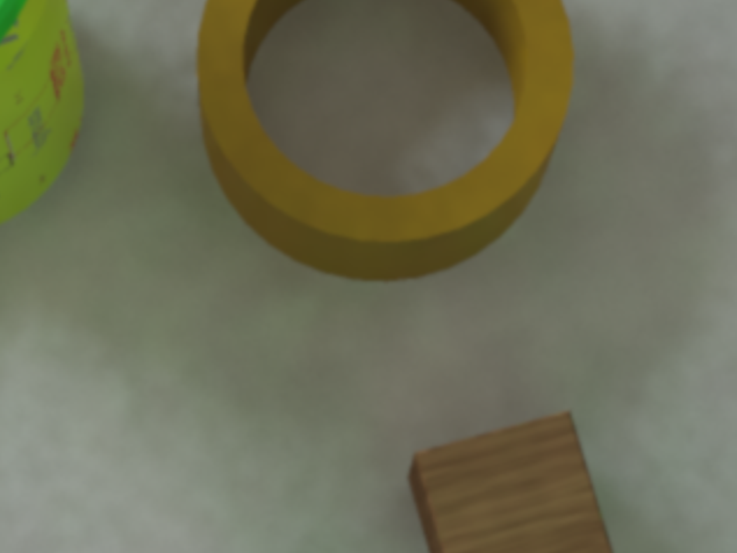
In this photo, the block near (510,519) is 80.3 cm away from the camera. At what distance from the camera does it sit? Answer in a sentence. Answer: In camera coordinates, the block near (510,519) has a depth of 80.3 cm.
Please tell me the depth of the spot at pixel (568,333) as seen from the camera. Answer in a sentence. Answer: The distance between the lens and the spot at pixel (568,333) is 85.8 cm.
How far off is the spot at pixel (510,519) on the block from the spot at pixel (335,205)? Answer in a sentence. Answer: From the spot at pixel (510,519) on the block to the spot at pixel (335,205) it is 9.4 cm.
